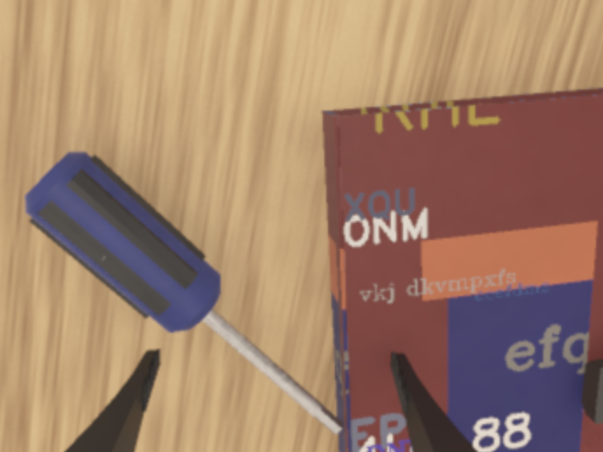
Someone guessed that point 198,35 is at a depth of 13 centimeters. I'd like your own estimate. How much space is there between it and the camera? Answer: Around 16.7 centimeters.
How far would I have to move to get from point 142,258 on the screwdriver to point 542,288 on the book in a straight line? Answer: Around 11.6 centimeters.
